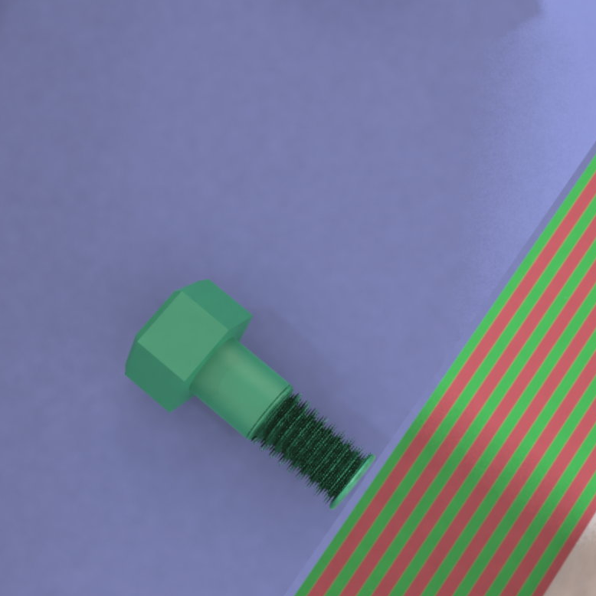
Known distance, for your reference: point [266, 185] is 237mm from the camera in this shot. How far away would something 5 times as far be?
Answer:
1185mm
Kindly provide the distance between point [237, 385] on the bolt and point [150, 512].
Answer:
40mm
